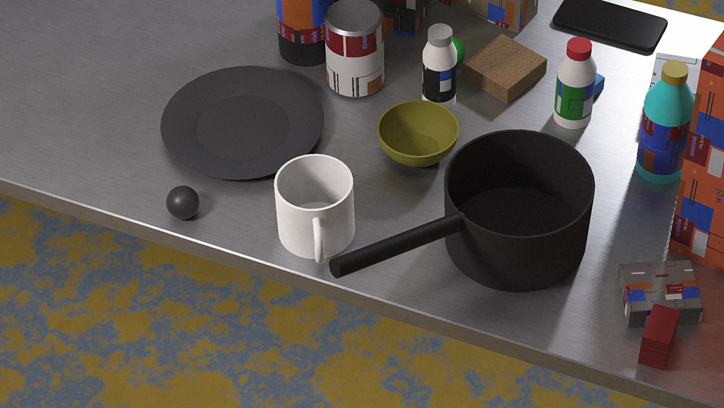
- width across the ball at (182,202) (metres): 0.04
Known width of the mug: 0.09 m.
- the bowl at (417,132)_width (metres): 0.1
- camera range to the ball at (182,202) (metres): 1.88
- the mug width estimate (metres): 0.09
